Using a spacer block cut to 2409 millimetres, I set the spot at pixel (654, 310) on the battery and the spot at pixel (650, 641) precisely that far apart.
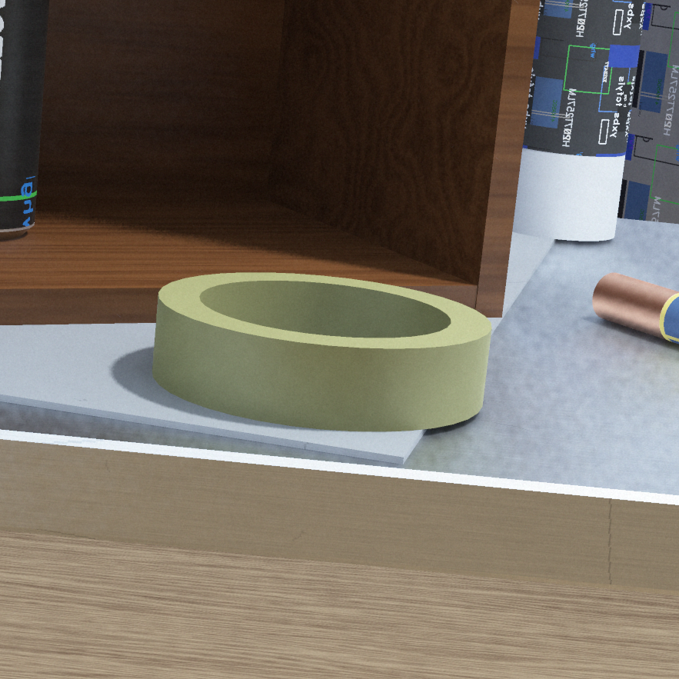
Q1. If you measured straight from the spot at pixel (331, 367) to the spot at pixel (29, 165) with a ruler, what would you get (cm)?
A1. 28.2

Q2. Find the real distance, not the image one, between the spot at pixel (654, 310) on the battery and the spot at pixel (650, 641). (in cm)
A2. 240.9

